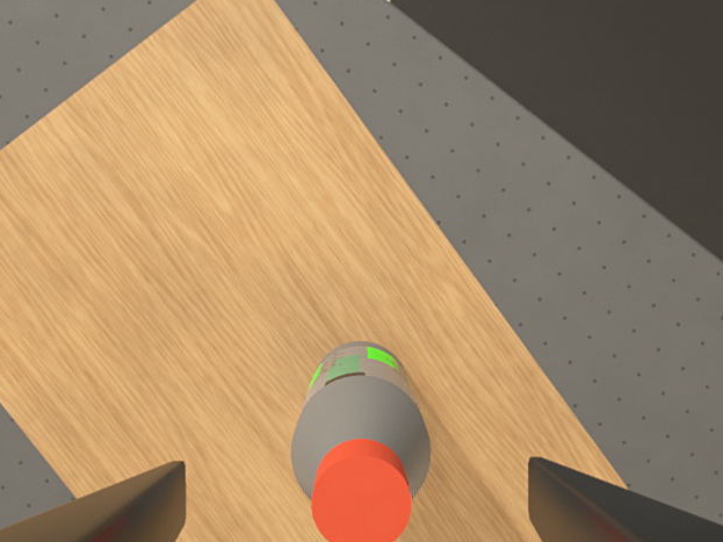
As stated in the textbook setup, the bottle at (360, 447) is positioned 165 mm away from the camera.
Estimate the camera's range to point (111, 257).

285 mm

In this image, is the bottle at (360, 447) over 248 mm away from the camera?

no

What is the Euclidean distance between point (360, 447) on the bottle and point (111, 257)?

198 mm

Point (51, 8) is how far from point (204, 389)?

231 mm

